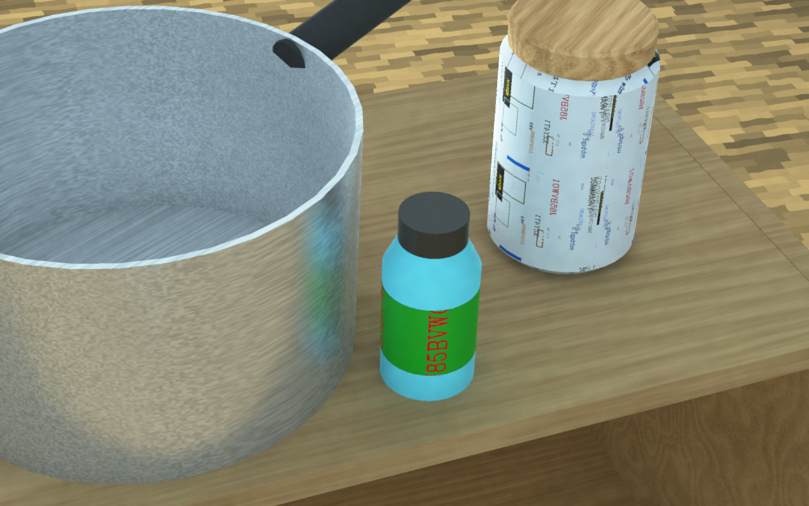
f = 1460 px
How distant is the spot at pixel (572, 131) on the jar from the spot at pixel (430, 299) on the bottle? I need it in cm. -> 11.2 cm.
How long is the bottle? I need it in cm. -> 9.4 cm.
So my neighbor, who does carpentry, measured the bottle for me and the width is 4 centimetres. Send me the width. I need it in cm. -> 4 cm.
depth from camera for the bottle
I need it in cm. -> 58.2 cm.
